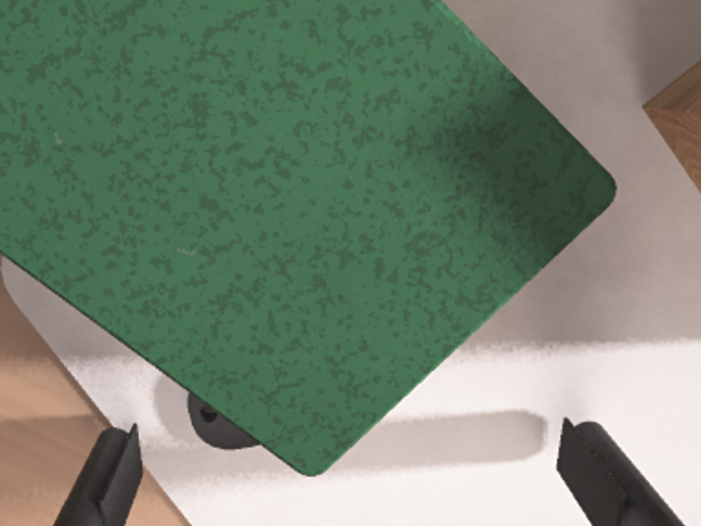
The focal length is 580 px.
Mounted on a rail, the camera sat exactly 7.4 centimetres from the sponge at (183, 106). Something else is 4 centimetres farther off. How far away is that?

11.4 centimetres

